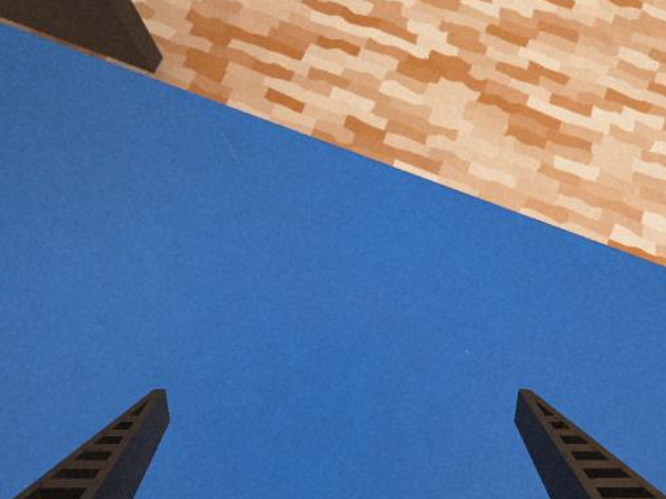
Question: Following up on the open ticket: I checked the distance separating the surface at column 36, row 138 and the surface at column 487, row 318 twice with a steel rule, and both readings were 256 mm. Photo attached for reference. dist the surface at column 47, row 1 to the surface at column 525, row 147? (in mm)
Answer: 1247 mm

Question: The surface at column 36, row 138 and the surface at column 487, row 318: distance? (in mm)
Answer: 256 mm

